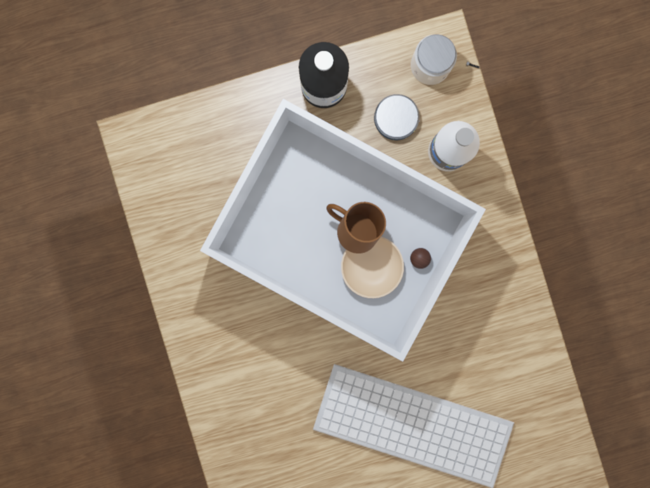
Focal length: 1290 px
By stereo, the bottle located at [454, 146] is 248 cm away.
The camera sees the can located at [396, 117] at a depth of 271 cm.
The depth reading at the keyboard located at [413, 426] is 272 cm.
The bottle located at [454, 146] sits 248 cm from the camera.
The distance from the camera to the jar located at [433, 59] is 259 cm.
